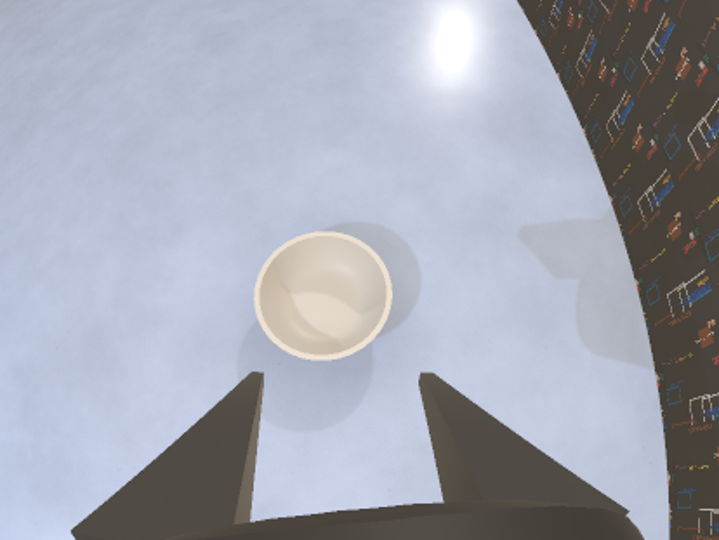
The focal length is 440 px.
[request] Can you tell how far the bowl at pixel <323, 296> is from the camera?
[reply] Approx. 10 in.
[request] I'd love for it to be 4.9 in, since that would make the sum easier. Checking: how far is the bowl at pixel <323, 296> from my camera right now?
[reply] Approx. 10 in.
